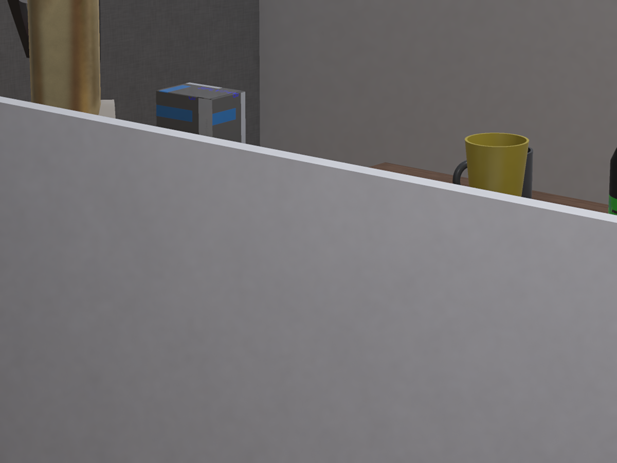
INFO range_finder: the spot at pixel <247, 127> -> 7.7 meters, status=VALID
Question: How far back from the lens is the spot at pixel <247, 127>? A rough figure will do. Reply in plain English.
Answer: 7.7 meters from the camera.

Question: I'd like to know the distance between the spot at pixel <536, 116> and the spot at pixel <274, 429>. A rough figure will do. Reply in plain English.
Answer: It comes to 4.6 meters.

